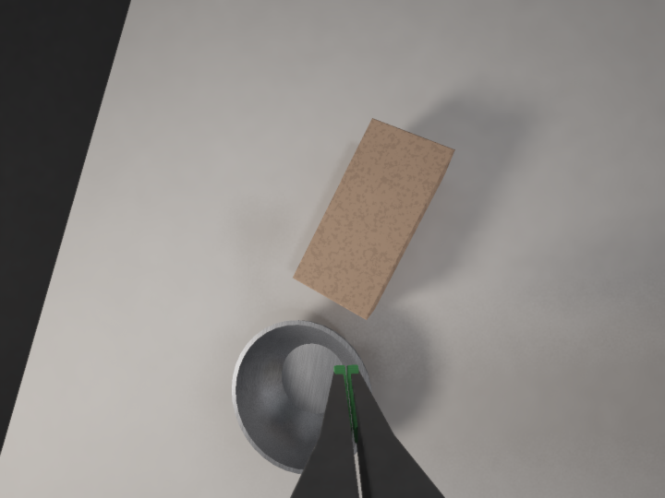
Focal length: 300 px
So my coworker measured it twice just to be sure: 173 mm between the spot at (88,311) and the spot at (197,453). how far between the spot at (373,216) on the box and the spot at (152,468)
296 mm
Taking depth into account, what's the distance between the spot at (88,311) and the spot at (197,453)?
173 mm
